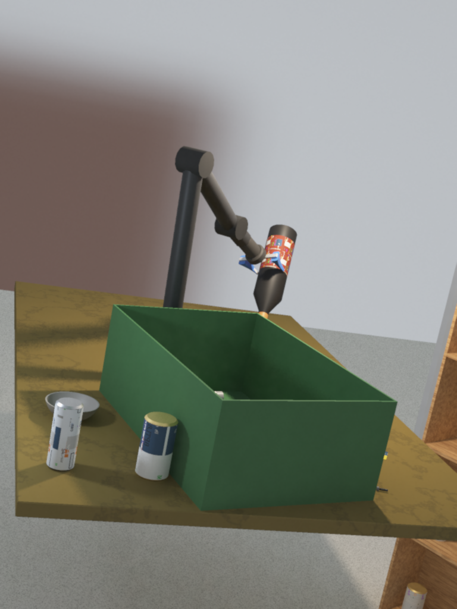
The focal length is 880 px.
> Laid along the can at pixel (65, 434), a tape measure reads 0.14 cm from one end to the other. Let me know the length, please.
Roughly 0.14 metres. The 0.14 cm figure must have the wrong number or unit.
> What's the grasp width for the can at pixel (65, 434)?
About 0.05 metres.
